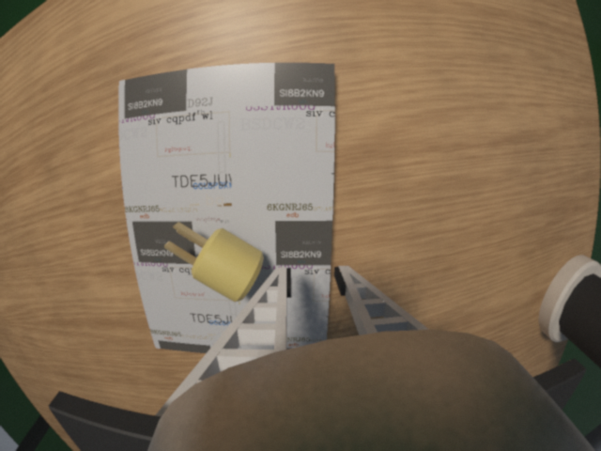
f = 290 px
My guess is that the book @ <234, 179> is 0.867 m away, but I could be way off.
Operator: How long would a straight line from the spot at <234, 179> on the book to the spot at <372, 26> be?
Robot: 0.123 m
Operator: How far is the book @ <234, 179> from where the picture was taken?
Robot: 0.156 m
